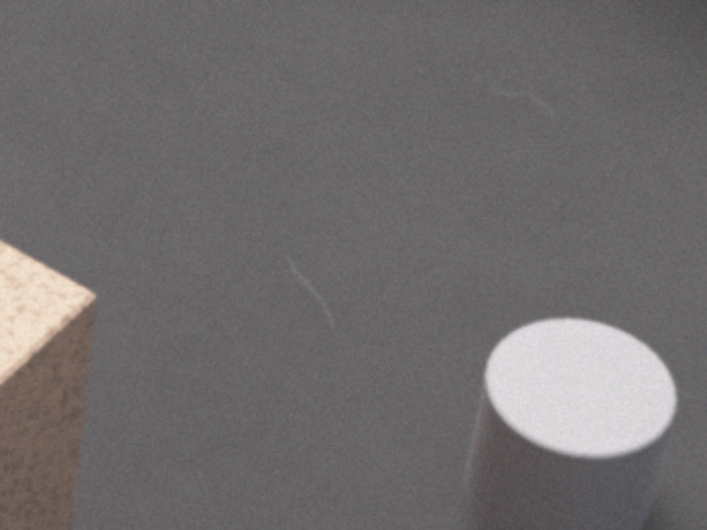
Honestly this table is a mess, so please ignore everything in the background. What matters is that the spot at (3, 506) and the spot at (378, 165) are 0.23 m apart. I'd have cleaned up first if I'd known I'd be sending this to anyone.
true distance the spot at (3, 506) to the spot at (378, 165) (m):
0.23
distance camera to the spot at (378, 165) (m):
1.05
